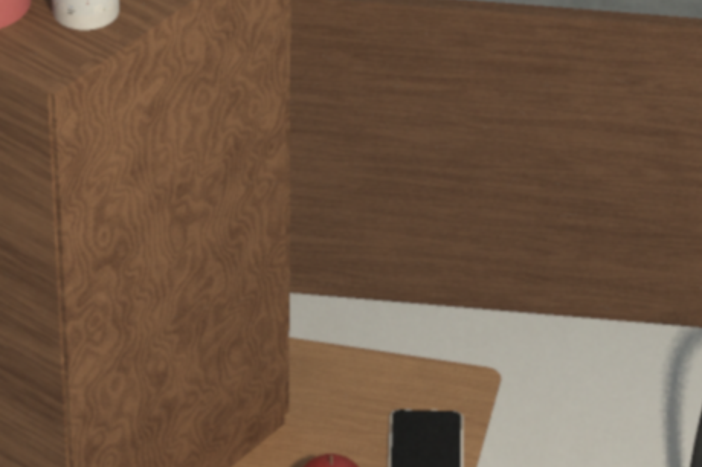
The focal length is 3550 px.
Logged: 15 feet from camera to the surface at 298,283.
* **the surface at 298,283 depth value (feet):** 15
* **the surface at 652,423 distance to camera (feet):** 13
